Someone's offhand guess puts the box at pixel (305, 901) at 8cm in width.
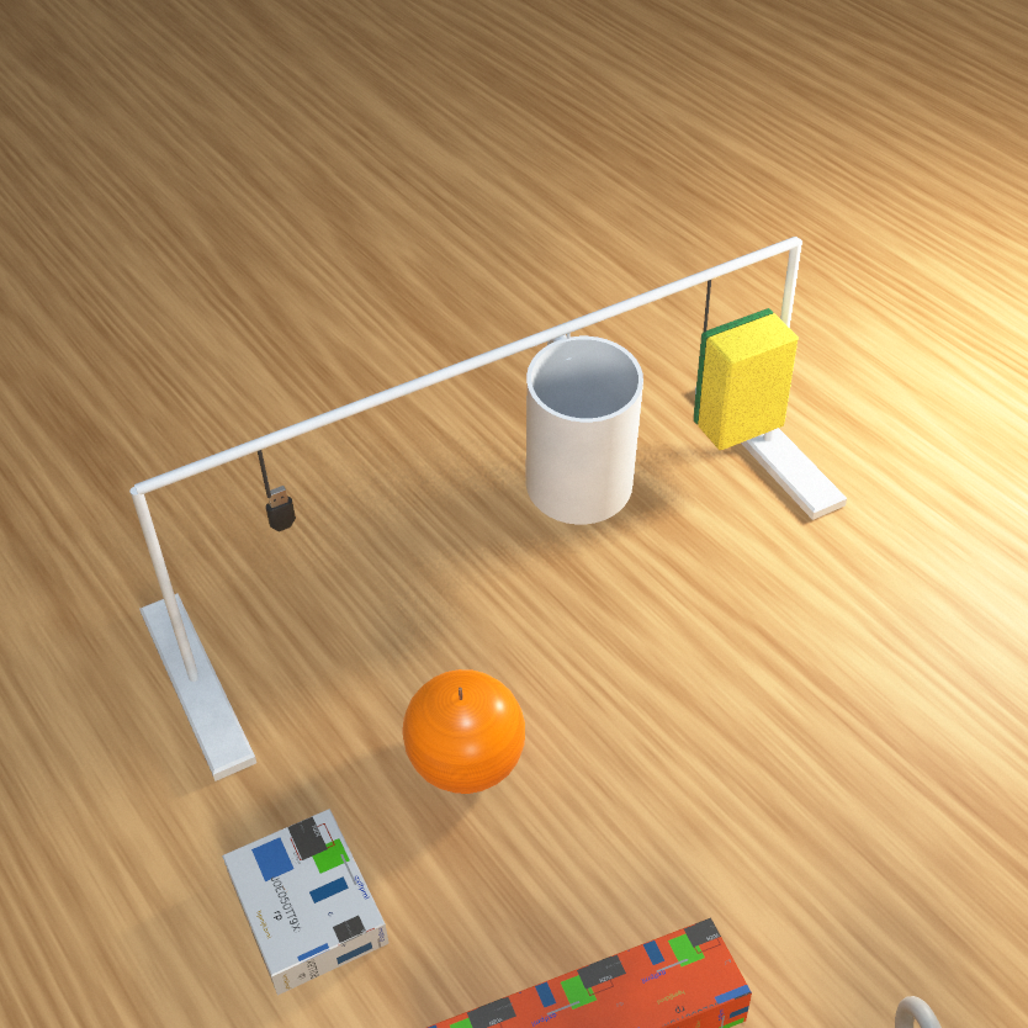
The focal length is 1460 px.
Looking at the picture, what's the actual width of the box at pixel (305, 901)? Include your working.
Depth ≈ 88.0 cm
Edge pixels: (249, 925), (361, 876)
Span in pixels = √((361 - 249)² + (925 - 876)²) = 122 px
Actual span = depth · span in pixels / focal length = 88.0 · 122 / 1460 = 7.4 cm
